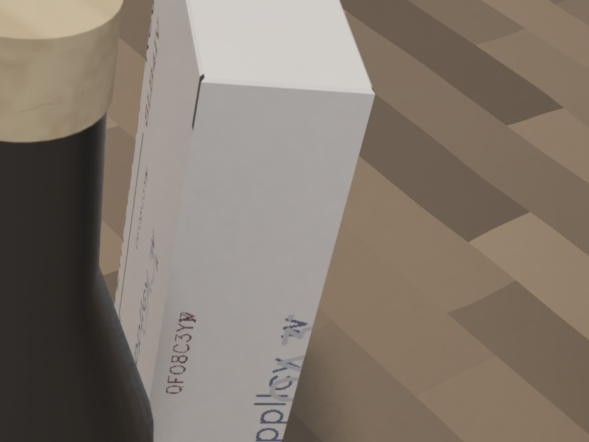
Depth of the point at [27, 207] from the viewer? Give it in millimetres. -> ~181 mm
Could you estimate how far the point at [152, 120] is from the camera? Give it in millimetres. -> ~351 mm
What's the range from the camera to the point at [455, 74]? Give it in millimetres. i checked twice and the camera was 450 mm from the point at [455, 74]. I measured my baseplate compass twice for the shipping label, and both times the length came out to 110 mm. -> 450 mm
